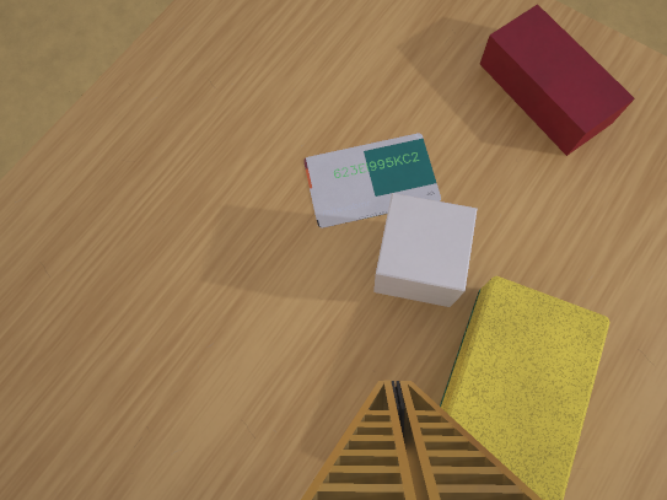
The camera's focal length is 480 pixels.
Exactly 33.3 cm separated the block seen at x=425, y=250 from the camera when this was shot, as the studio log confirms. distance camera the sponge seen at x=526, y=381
32 cm.
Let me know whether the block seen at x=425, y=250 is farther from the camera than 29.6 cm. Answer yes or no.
Yes.
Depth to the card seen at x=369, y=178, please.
41.8 cm.
